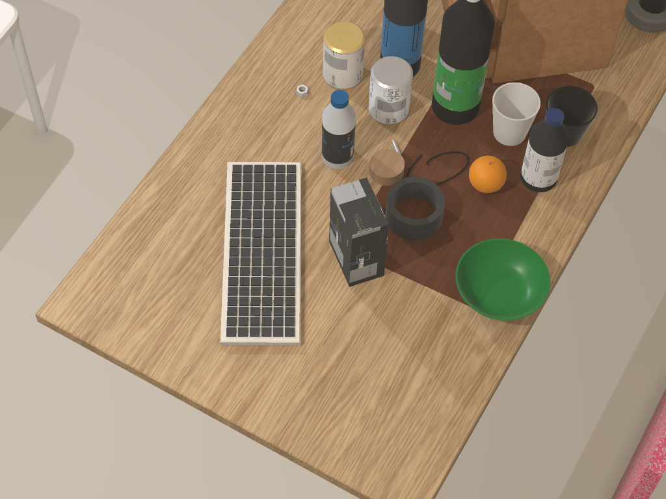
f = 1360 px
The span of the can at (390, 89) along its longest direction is 0.4 feet.
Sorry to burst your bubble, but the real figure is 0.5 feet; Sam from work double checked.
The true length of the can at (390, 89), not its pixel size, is 0.5 feet.
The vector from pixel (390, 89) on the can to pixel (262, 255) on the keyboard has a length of 1.5 feet.
